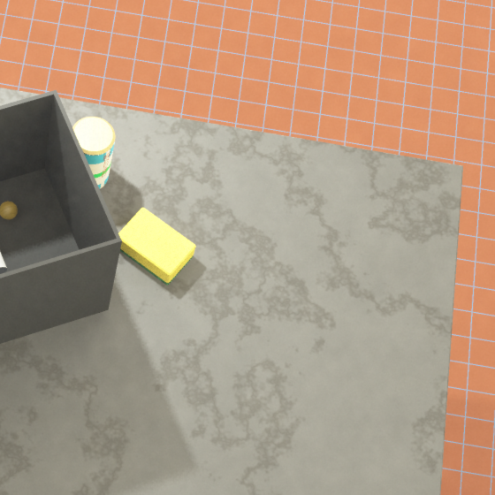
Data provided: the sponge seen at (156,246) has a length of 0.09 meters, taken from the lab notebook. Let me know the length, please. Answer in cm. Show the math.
True size = 9.0 cm (your figure)
There's nothing to calculate: the length is 9.0 cm.
